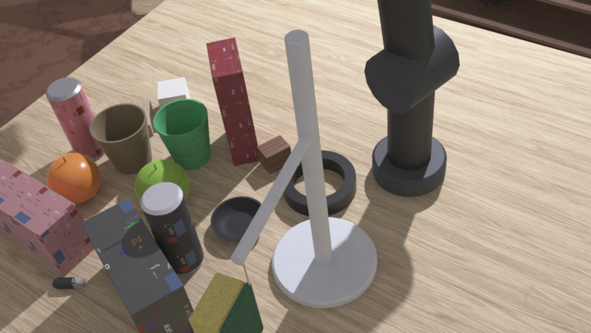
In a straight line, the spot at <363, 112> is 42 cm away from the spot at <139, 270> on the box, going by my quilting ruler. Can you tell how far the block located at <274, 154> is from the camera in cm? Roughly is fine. ~89 cm
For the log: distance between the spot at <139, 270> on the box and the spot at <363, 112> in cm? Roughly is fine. 42 cm
